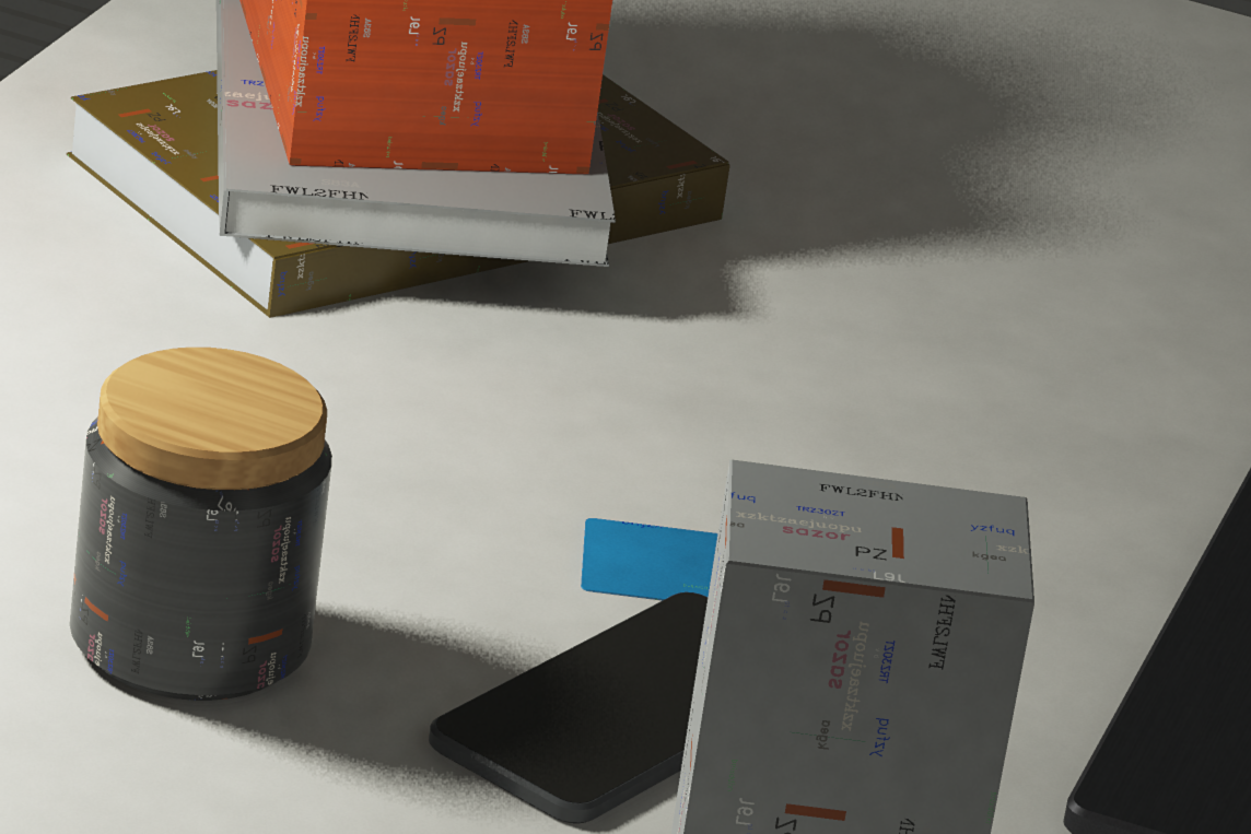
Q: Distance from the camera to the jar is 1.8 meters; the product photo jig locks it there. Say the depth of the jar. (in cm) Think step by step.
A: Distance ≈ 180.0 cm (your figure)
No estimate is needed, so the answer is 180.0 cm.
